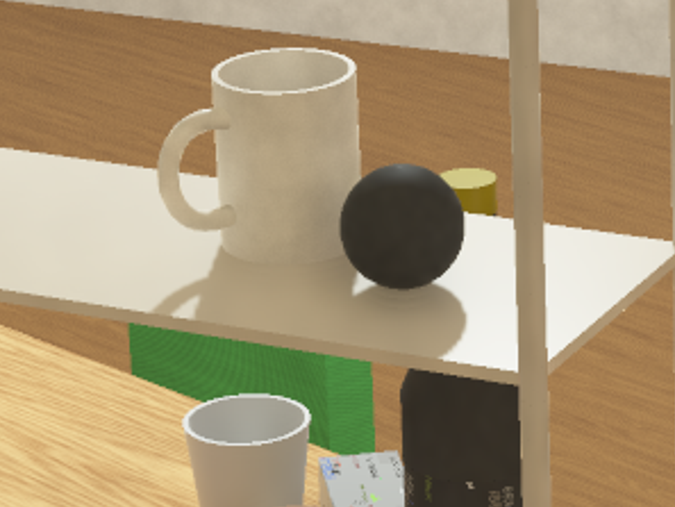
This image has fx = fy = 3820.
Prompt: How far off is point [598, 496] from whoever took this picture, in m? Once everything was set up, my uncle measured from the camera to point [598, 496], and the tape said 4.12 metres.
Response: 4.12 metres

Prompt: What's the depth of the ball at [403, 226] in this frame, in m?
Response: around 1.64 metres

